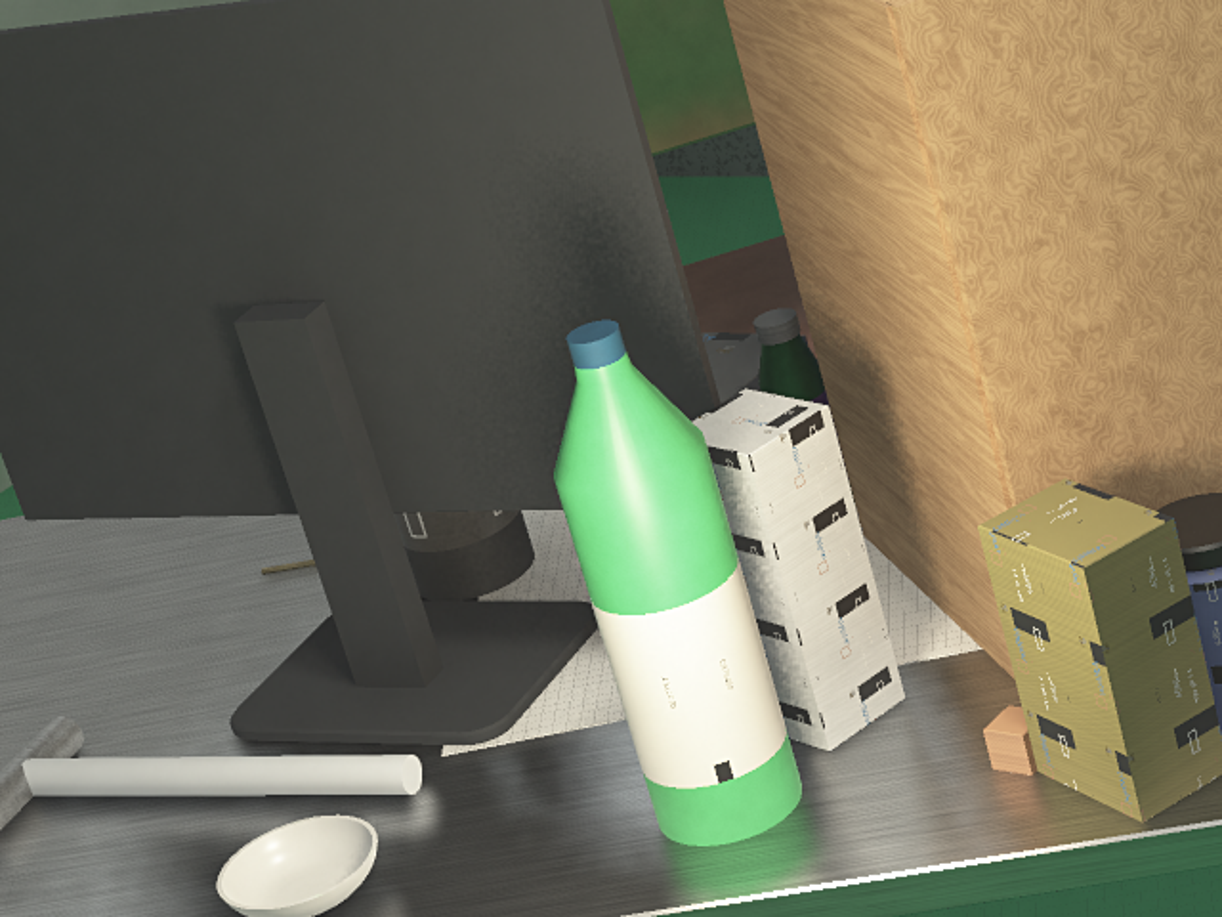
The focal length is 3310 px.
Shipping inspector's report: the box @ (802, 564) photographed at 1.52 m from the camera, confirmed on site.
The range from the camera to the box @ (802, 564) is 1.52 m.
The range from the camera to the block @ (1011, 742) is 1.48 m.
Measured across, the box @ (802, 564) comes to 0.06 m.
